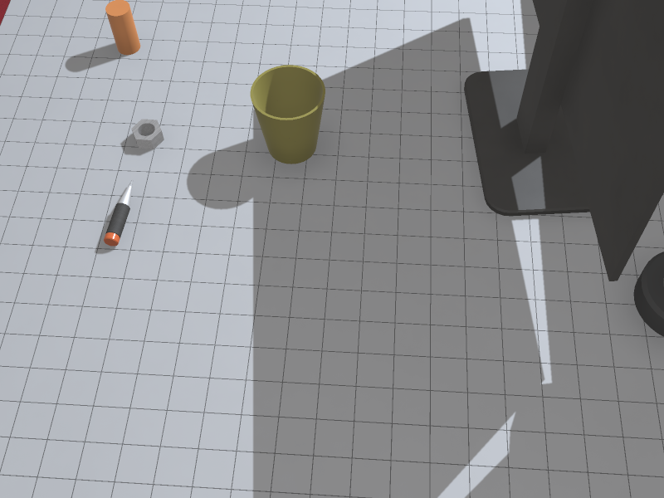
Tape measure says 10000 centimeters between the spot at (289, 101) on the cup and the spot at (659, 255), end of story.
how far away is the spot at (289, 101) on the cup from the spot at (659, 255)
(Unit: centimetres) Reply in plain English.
That 10000 centimeters doesn't fit this picture. I'd estimate 44.6 centimeters.
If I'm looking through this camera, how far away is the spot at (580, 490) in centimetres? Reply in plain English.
Close to 77 centimeters.
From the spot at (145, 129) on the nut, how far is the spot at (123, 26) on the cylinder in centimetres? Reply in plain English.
~14.5 centimeters
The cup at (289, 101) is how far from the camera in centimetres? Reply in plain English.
I'd estimate 98.5 centimeters.
